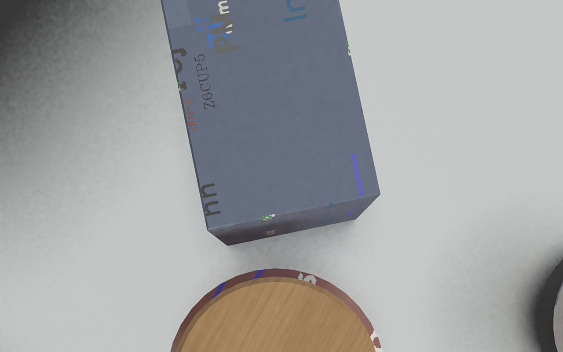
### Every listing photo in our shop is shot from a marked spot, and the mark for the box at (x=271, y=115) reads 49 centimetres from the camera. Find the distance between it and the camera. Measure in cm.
49

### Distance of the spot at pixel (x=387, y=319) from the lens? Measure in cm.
65.7

